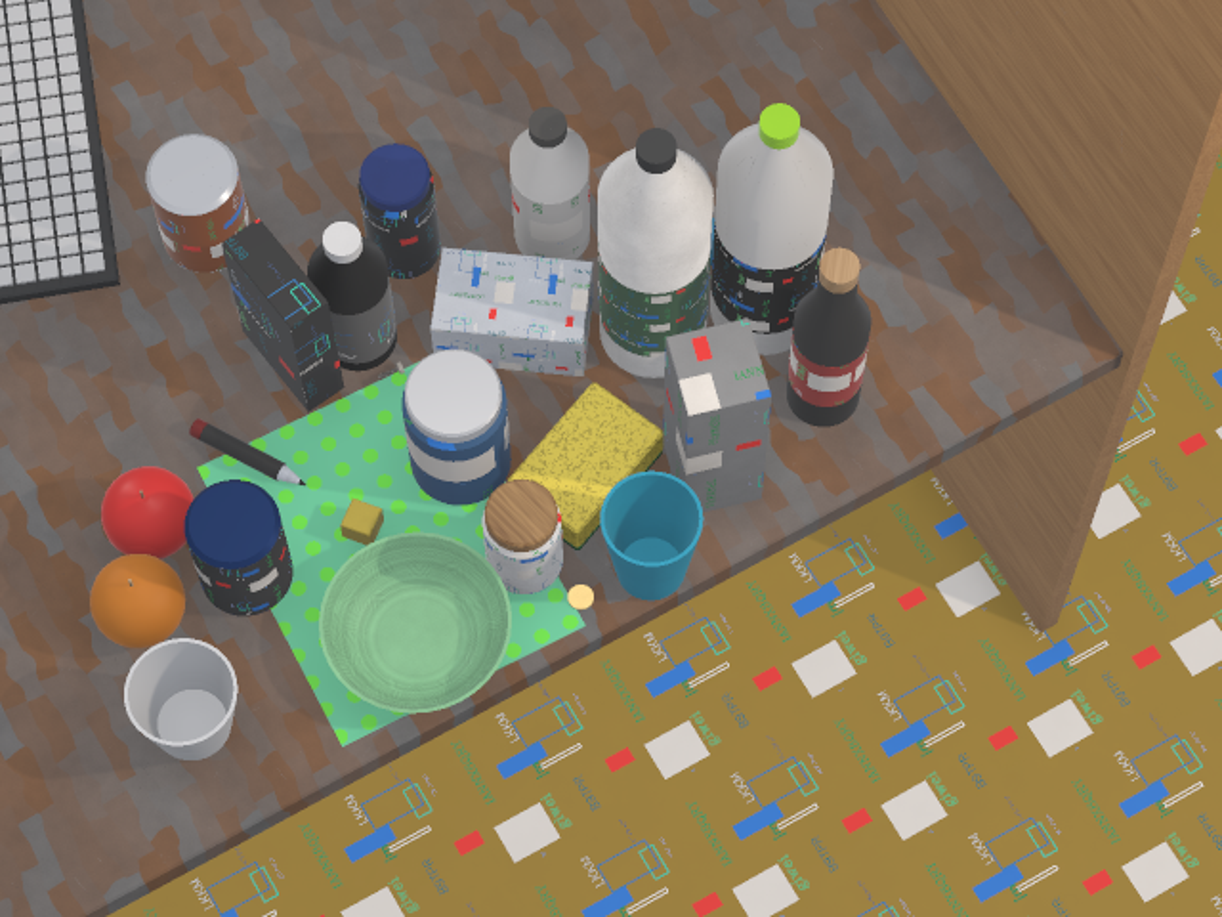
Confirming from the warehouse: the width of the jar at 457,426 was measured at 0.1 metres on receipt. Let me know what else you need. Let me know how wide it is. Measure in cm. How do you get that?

Actual size ≈ 10.0 cm (your figure)
Answer: 10.0 cm
